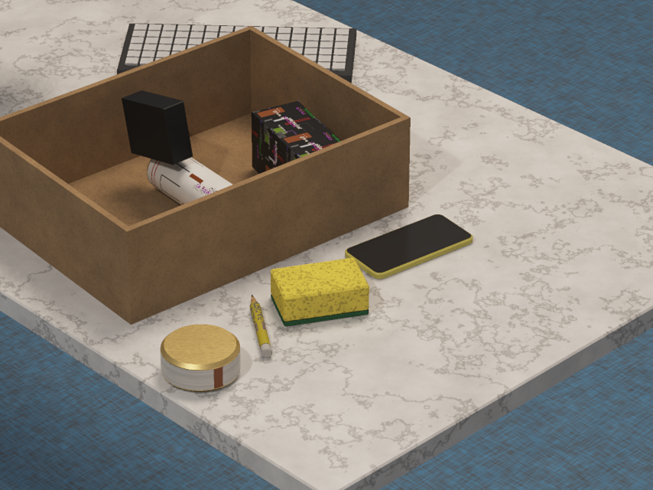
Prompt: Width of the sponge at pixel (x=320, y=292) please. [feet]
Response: 0.2

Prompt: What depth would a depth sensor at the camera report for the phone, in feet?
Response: 9.8

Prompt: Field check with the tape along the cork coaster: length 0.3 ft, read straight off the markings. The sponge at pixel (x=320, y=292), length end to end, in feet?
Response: 0.3

